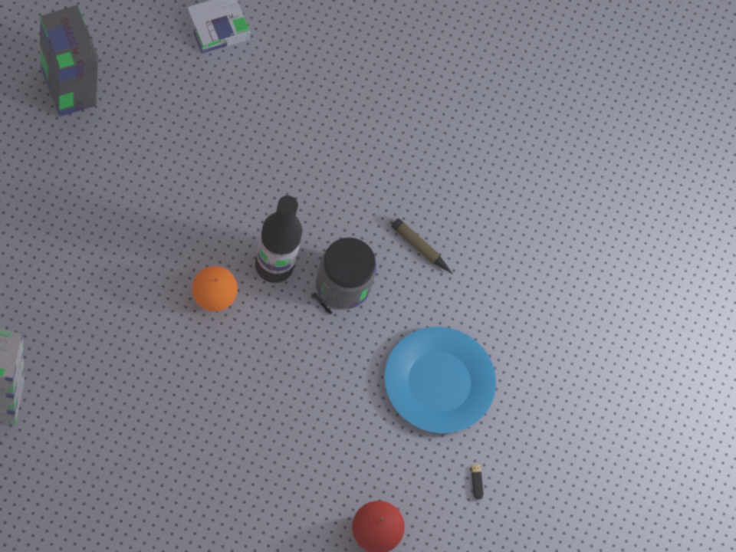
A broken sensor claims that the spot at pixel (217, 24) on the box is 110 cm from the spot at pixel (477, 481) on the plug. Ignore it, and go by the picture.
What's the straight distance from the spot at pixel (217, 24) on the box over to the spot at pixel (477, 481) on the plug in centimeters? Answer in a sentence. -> It's about 84 centimeters.
